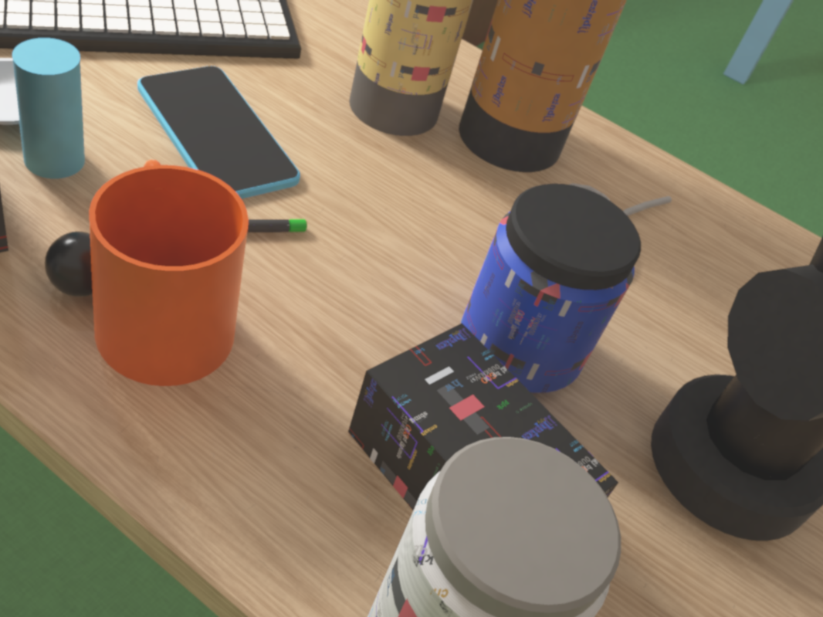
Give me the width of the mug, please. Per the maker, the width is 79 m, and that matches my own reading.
Roughly 79 mm. The 79 m figure must have the wrong number or unit.
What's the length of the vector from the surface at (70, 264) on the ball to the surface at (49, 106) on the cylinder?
120 mm
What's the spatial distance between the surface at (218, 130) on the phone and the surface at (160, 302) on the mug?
247 mm
